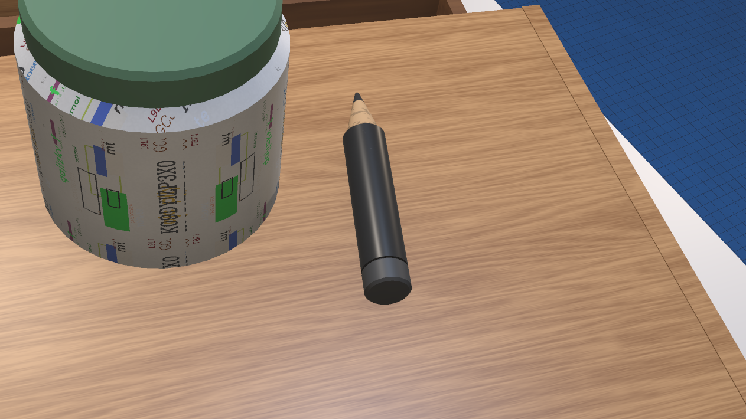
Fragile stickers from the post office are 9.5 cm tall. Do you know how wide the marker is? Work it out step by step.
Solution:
Distance: about 38.1 cm
Edge pixels: (351, 201), (395, 195)
Apparent span = sqrt((395 - 351)^2 + (201 - 195)^2) = 44 px
Focal length: about 1010 px
True span = distance * apparent span / focal length = 38.1 * 44 / 1010 = 1.7 cm
